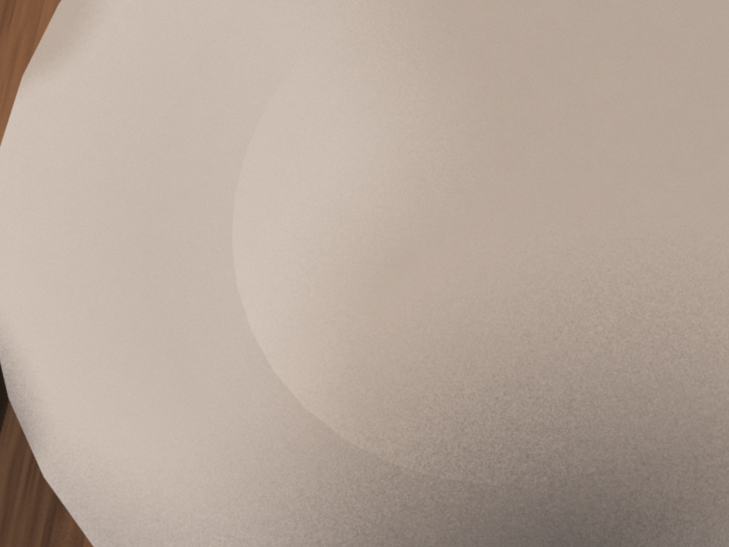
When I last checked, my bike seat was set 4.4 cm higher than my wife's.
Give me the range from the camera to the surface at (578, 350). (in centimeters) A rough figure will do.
About 30 cm.
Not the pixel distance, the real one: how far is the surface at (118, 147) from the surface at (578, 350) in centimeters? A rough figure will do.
About 11 cm.
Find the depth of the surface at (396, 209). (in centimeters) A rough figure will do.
About 32 cm.
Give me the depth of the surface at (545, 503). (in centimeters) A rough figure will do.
About 29 cm.
